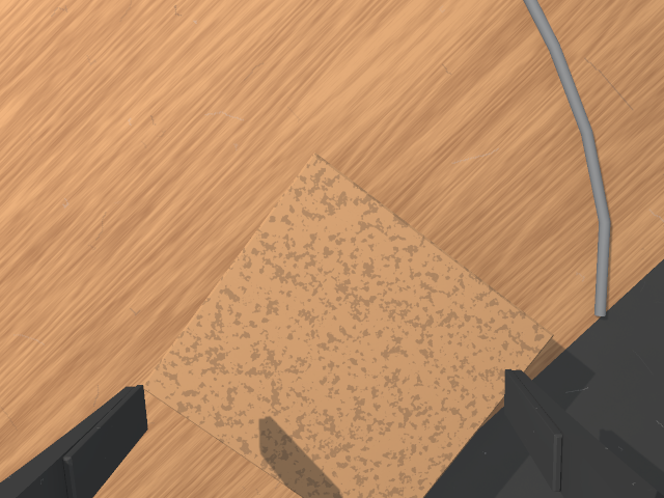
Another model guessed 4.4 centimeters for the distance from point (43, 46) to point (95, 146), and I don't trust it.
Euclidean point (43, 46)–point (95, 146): 4.8 centimeters
